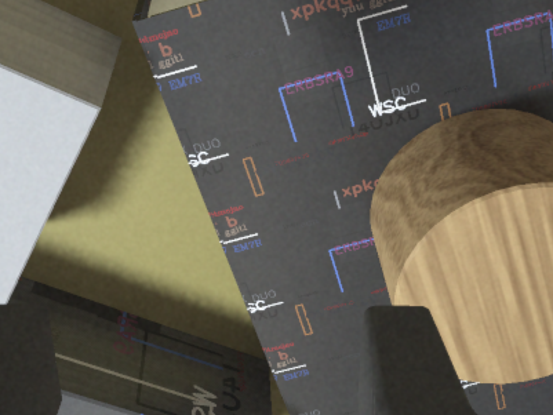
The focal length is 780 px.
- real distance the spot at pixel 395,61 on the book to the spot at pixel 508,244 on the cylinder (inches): 2
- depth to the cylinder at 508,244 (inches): 6.9
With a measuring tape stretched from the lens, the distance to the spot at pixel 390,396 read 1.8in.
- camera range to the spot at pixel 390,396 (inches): 1.8
